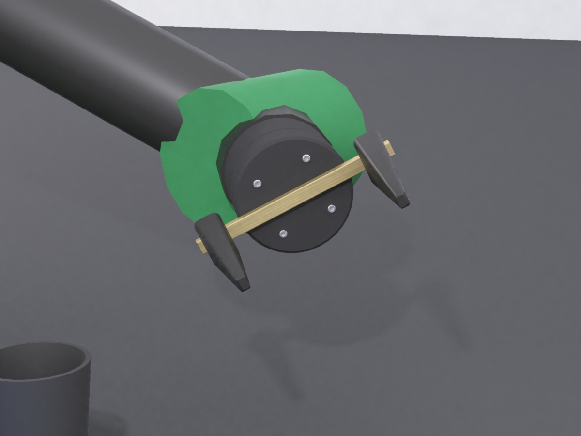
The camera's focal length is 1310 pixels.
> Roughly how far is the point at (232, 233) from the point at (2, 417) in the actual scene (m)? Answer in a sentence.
I'd say 0.177 m.
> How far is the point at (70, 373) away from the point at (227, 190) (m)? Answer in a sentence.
It comes to 0.187 m.
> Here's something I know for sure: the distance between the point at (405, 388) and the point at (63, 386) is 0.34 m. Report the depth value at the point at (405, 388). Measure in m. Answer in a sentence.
It's 1.003 m away.
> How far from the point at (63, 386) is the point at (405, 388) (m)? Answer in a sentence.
It comes to 0.34 m.
